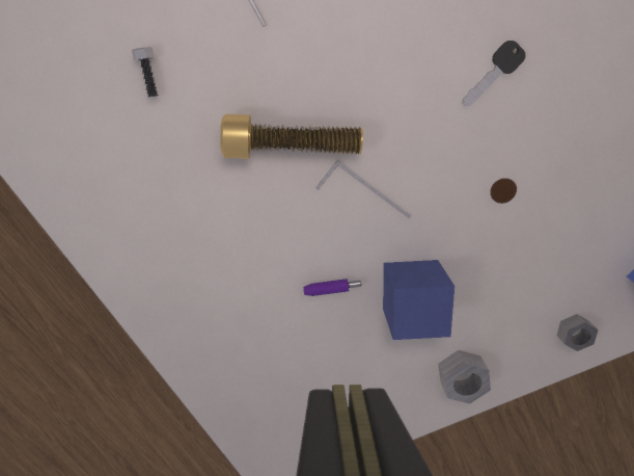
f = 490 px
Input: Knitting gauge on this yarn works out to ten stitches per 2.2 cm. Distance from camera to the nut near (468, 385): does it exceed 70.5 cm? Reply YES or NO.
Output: NO
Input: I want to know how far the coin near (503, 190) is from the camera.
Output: 38.3 cm
